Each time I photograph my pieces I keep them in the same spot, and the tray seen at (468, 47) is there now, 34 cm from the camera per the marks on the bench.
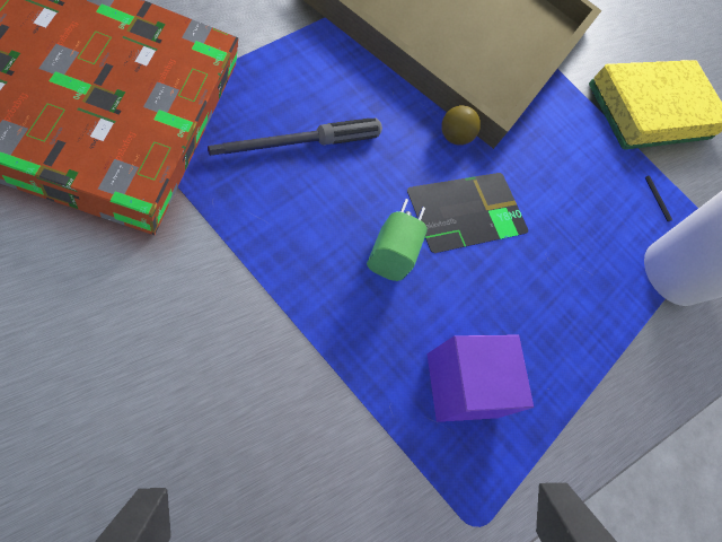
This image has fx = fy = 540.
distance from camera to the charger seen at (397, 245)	24.1 cm
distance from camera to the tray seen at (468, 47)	34 cm
